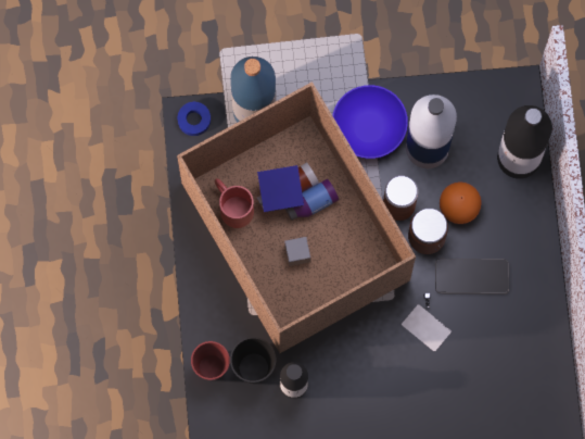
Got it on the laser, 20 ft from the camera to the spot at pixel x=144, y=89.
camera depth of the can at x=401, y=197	16.6 ft.
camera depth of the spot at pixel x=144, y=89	20 ft.
